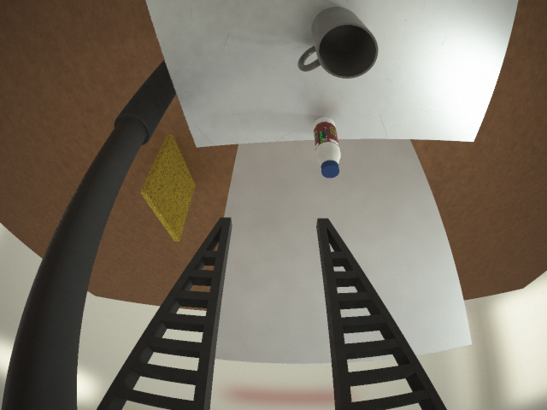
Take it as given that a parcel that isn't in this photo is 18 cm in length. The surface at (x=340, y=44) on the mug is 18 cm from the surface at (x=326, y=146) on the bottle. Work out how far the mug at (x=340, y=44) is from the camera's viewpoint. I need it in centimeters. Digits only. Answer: 40.2
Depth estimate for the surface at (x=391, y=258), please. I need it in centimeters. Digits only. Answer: 70
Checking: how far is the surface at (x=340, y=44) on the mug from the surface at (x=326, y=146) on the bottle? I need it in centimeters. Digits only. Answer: 18
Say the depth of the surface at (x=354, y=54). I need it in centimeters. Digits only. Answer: 38.6
